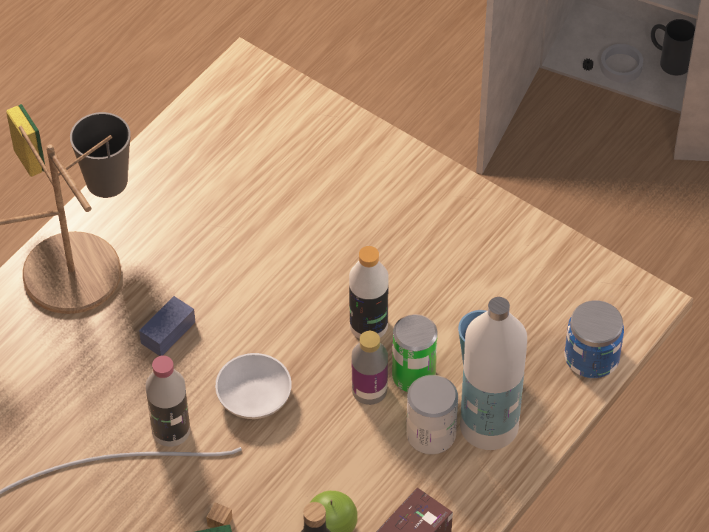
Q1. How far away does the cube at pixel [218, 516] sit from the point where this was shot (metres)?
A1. ~3.35 m.

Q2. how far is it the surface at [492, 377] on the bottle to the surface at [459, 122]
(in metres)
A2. ~1.81 m.

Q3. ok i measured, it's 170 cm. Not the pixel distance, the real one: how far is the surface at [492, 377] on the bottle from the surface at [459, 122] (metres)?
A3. 1.7 m.

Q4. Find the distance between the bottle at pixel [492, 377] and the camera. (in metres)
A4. ~3.08 m.

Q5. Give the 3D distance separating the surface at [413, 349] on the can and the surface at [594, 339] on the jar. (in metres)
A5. ~0.25 m.

